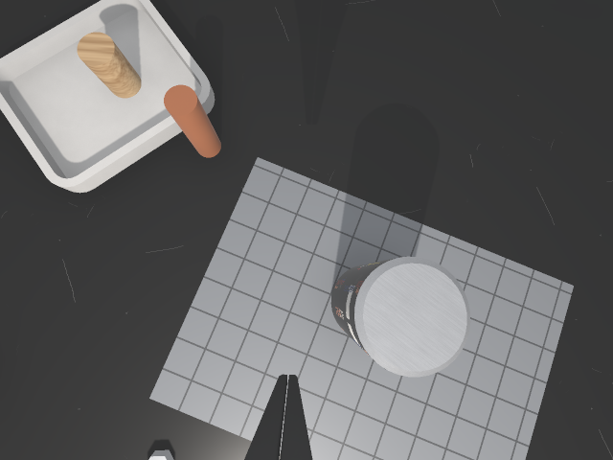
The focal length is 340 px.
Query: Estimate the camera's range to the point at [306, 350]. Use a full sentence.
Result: Relative to the camera, the point at [306, 350] sits at a depth of 30.2 cm.
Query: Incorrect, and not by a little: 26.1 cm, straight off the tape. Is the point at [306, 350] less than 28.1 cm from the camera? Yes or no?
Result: Yes.
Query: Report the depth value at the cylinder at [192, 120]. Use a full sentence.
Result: The cylinder at [192, 120] has a depth from the camera of 21.7 cm.
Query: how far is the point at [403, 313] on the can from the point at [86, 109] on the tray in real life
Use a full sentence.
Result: The direct distance between the point at [86, 109] on the tray and the point at [403, 313] on the can works out to 28.5 cm.
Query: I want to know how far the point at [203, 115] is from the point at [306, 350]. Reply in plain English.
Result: Straight-line distance, the point at [203, 115] to the point at [306, 350]: 18.2 cm.
